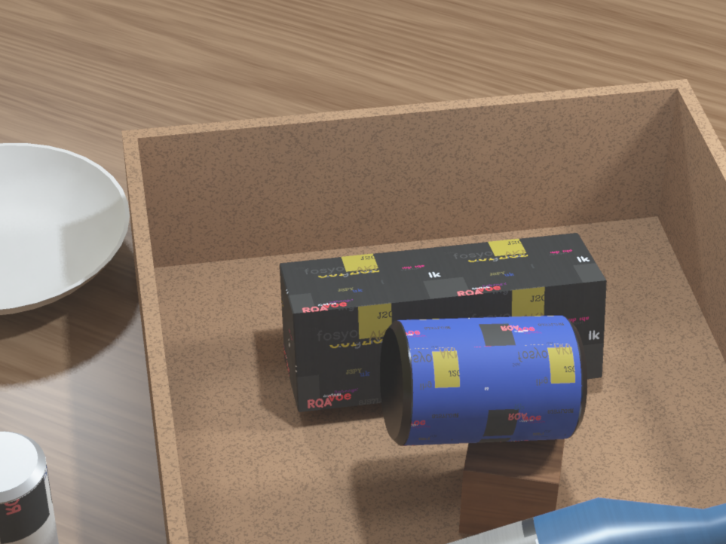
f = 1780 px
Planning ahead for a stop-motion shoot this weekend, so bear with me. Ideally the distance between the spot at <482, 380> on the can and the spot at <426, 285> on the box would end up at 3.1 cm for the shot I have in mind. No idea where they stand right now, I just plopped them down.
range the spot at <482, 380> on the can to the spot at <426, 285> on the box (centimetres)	13.8
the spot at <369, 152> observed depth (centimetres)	125
